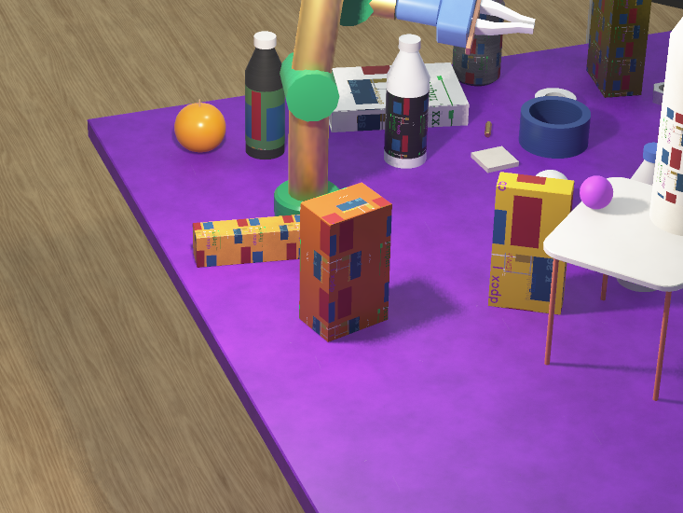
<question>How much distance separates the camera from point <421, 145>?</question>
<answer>9.2 ft</answer>
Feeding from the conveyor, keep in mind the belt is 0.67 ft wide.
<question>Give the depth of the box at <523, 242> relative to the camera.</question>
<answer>8 ft</answer>
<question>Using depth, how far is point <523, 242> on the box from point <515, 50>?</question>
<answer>7.8 ft</answer>
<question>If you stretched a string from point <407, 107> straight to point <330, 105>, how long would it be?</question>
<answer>0.7 ft</answer>
